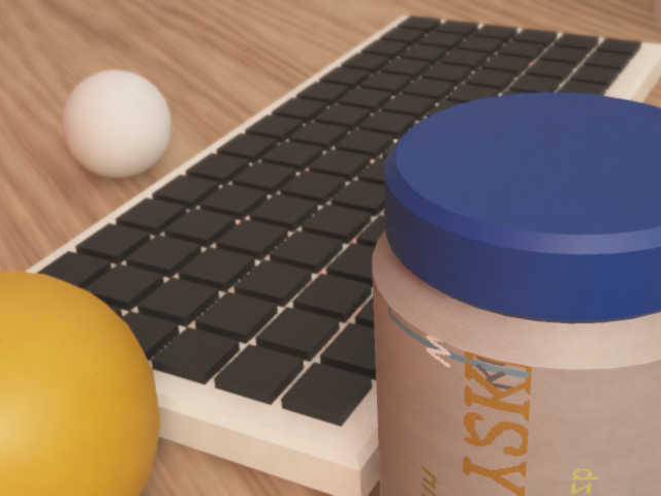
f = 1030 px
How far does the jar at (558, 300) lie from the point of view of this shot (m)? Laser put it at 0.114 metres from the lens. It's 0.114 metres away.
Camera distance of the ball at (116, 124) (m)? 0.284 metres from the camera.
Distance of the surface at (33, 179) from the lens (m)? Depth: 0.306 metres.
